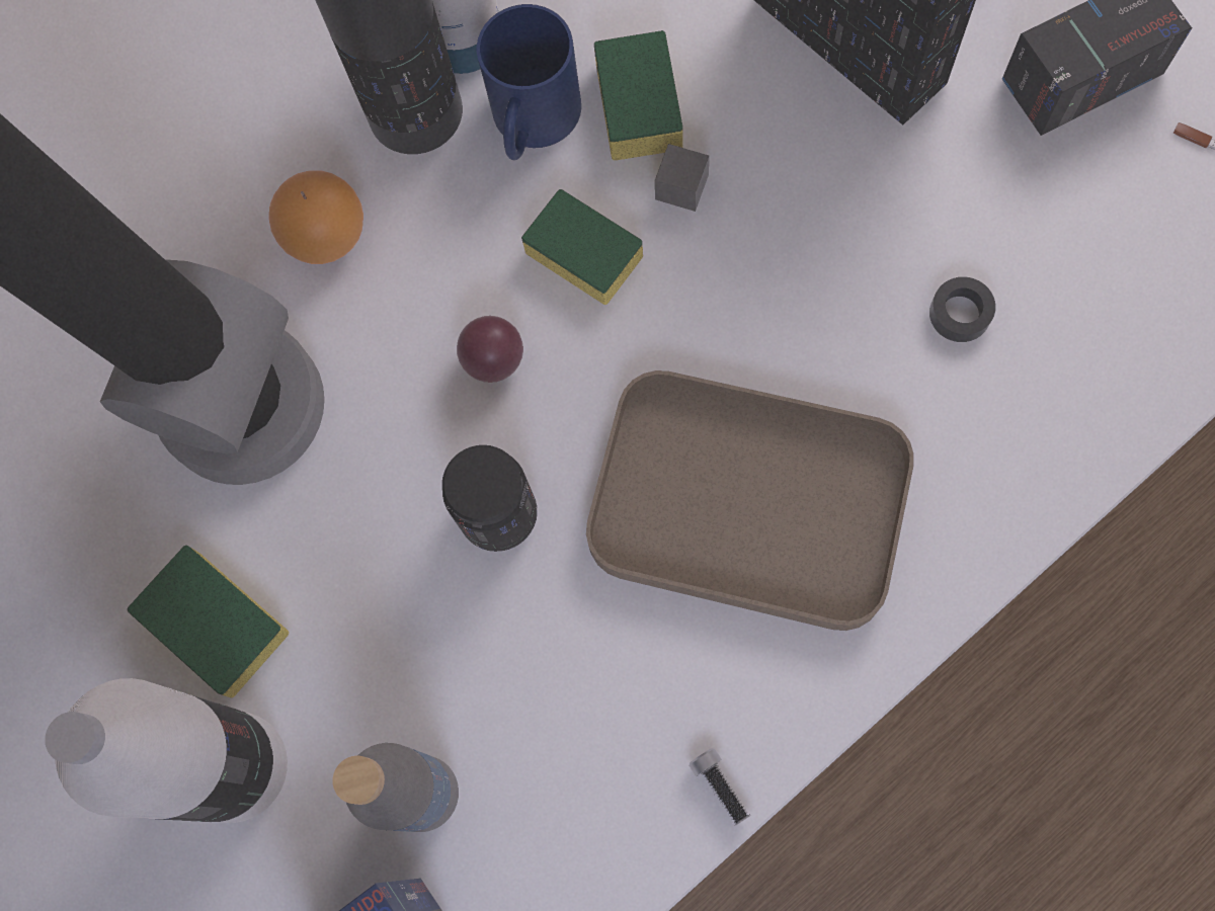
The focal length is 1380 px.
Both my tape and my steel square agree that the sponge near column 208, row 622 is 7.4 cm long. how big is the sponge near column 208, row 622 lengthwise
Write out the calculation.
Real size = 7.4 cm (as stated)
There's nothing to calculate: the length is 7.4 cm.
